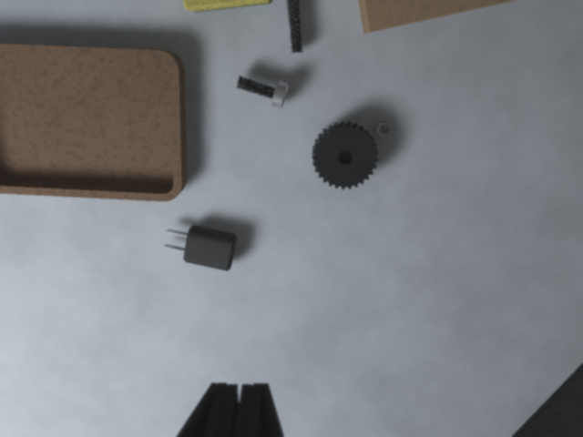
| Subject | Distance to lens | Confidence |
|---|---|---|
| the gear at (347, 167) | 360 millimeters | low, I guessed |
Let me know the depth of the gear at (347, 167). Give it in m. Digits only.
0.381

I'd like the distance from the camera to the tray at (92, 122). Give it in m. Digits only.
0.394

